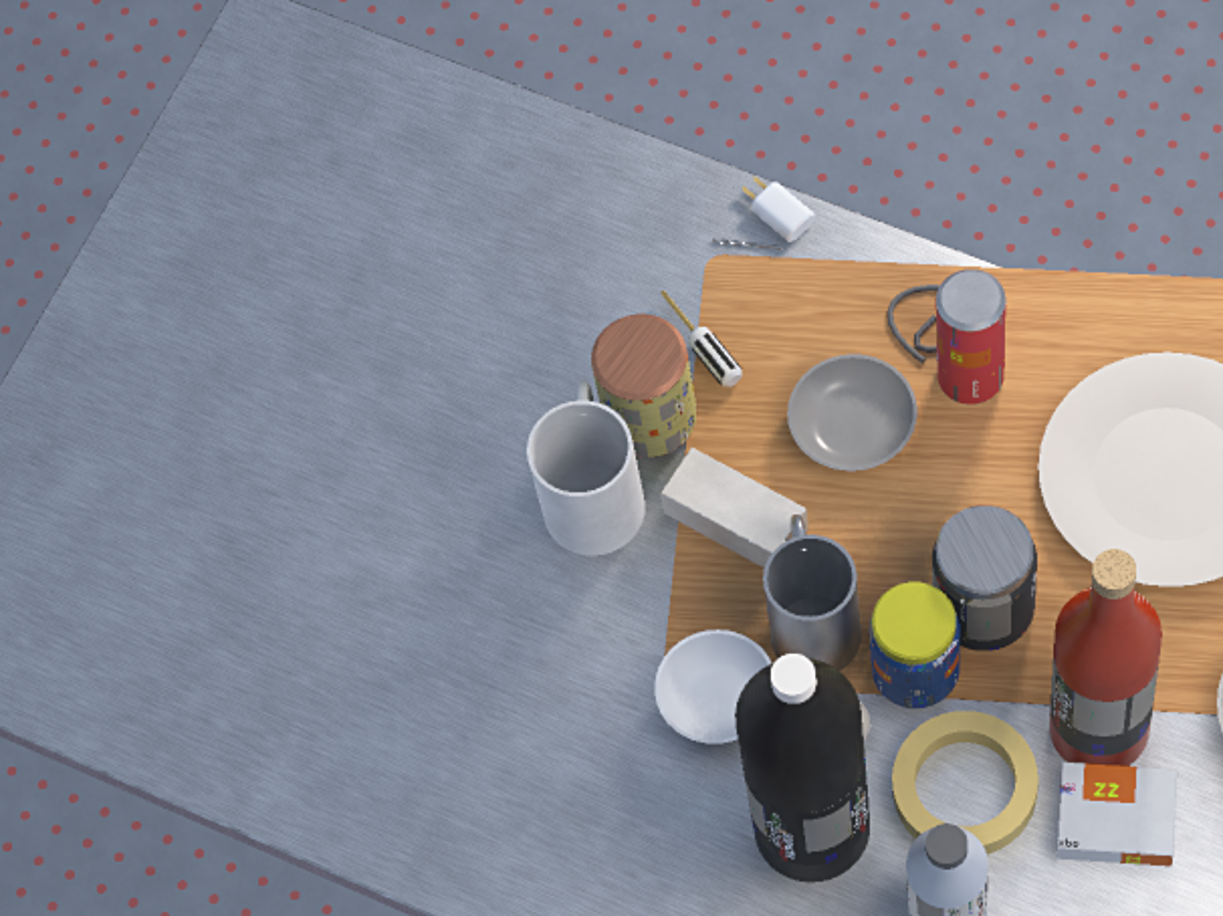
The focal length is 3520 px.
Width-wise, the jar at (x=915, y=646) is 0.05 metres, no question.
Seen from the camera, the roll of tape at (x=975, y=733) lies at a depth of 2.01 metres.
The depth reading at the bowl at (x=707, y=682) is 2.05 metres.
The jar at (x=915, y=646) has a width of 0.05 metres.
